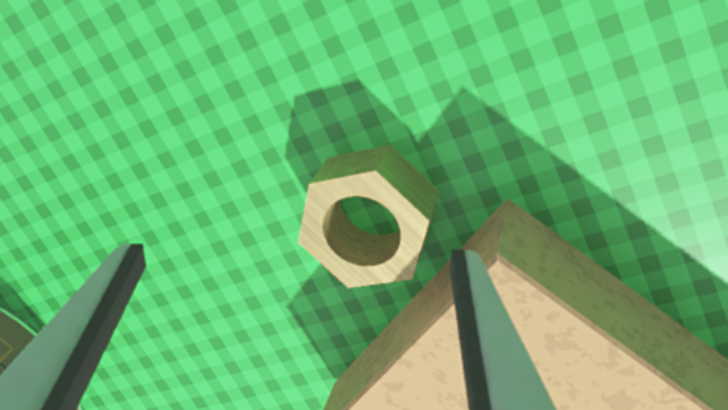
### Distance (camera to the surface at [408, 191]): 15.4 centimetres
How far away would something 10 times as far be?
That would be 154 centimetres.

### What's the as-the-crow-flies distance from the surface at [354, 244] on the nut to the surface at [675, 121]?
7 centimetres

